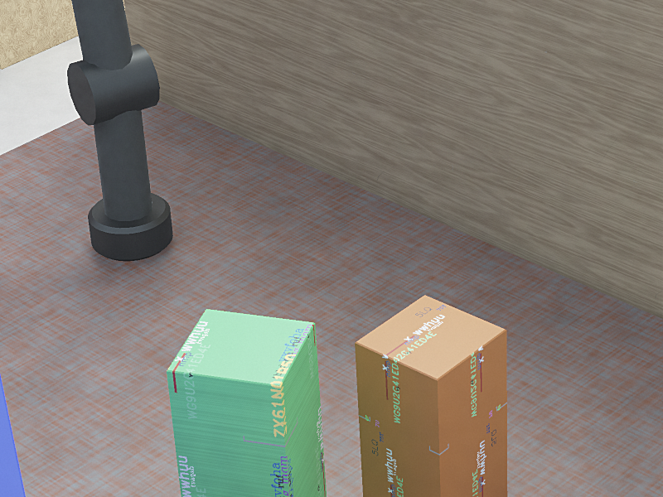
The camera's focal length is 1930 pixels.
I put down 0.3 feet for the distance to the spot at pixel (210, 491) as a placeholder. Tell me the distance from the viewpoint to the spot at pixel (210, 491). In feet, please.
4.1 feet.
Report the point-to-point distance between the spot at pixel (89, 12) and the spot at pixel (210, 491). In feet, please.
1.8 feet.
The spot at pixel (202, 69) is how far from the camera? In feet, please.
6.4 feet.
